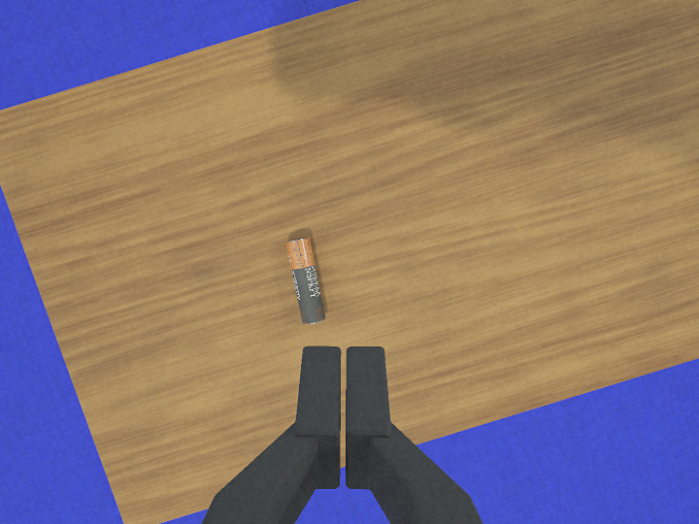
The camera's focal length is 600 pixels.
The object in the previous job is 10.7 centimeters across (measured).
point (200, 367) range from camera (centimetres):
36.8
